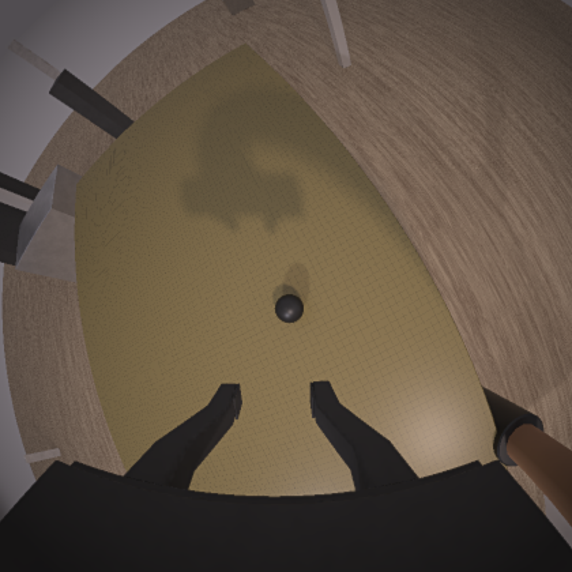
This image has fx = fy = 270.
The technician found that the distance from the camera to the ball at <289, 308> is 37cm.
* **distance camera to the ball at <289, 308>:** 37cm
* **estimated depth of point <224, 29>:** 166cm
